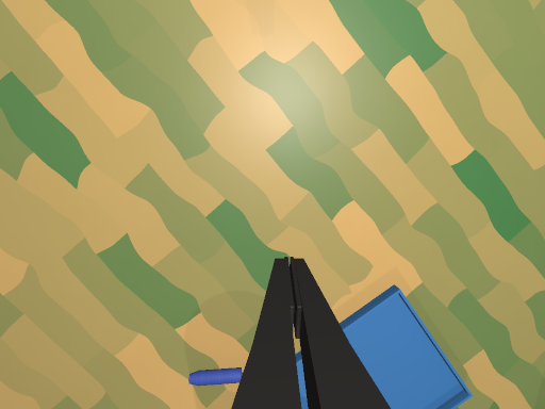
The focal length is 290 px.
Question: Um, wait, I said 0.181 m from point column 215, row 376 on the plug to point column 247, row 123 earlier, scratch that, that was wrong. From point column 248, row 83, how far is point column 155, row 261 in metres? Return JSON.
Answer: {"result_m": 0.154}

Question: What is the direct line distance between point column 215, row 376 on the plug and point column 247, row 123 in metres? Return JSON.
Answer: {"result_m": 0.2}

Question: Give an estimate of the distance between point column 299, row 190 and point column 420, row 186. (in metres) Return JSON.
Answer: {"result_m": 0.099}

